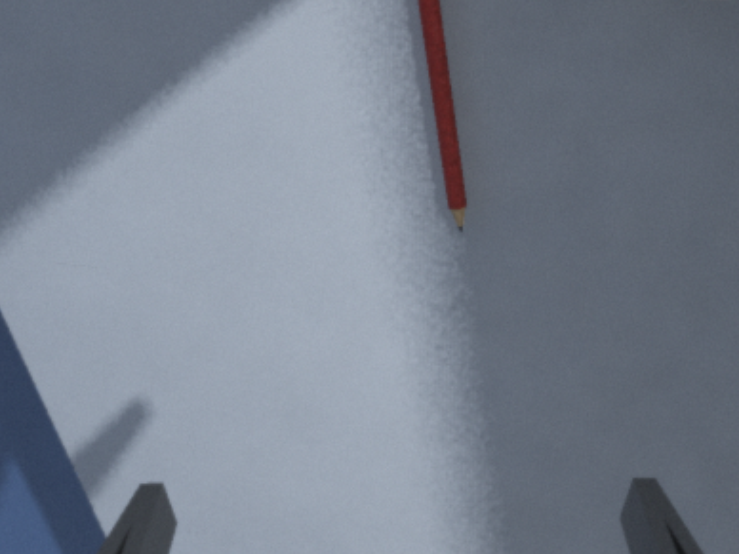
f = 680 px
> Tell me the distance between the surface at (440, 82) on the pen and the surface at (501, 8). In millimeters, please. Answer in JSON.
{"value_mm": 39}
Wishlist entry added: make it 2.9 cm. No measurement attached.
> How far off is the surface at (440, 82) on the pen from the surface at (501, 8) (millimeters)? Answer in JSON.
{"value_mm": 39}
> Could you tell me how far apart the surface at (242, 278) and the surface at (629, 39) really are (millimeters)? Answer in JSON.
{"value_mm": 212}
